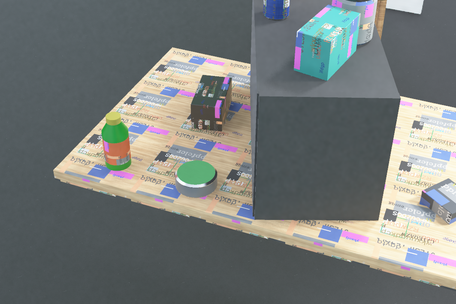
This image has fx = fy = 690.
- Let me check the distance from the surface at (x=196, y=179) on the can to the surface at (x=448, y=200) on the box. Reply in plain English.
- 0.5 m or so.
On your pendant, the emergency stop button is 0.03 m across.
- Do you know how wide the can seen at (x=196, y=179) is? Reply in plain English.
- 0.08 m, roughly.
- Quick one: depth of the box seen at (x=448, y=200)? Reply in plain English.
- Depth: 1.35 m.
